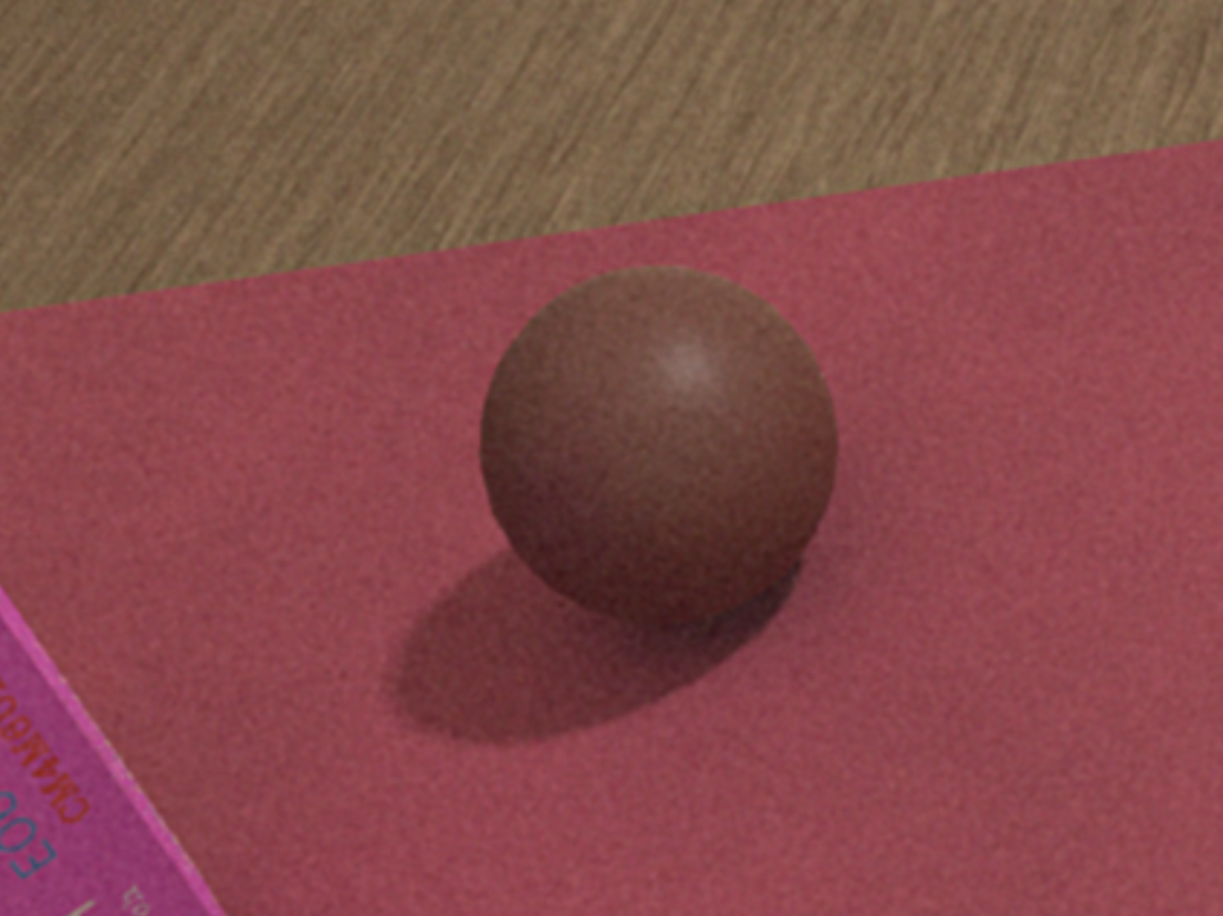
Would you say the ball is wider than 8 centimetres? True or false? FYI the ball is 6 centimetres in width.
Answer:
false
